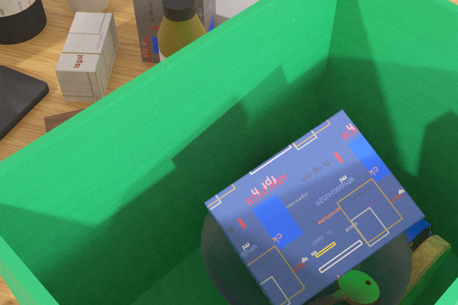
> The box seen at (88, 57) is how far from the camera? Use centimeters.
60.2 centimetres
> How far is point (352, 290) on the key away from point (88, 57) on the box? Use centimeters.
37.2 centimetres
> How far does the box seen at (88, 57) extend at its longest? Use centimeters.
10.5 centimetres
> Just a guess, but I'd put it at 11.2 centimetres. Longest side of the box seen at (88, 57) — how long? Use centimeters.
10.5 centimetres
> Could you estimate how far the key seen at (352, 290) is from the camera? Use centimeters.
36.5 centimetres
